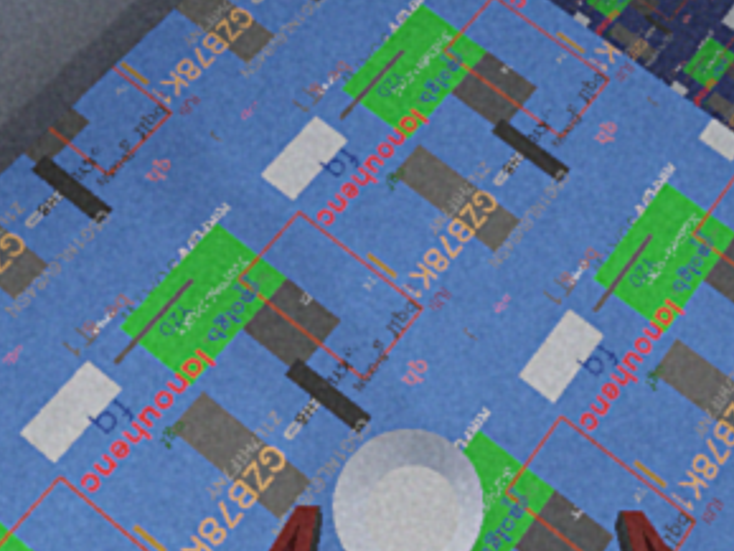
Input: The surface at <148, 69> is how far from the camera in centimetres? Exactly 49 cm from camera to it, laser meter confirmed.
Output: 49 cm
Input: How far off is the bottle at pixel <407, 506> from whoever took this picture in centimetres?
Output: 24.1 cm
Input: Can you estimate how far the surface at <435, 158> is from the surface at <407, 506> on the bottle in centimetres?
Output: 27.9 cm
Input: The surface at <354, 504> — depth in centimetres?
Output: 27.4 cm
